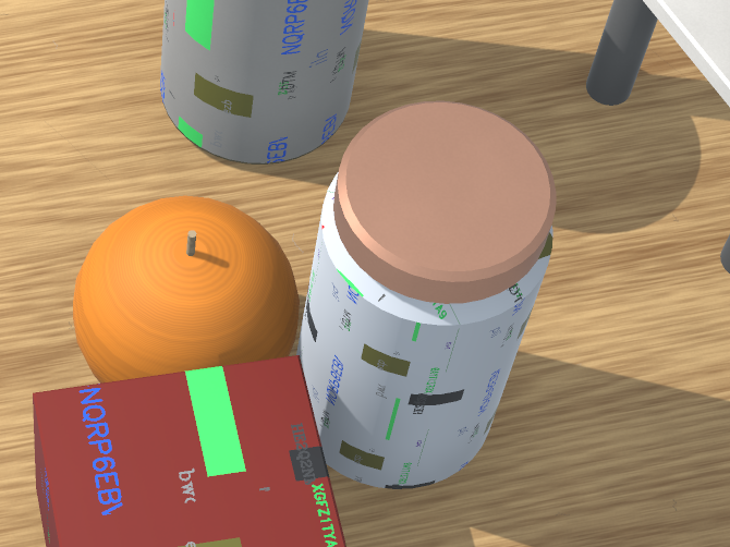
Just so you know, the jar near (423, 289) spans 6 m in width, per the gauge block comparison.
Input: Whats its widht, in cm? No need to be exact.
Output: About 6 cm, going by the photo. Is 6 m a typo?
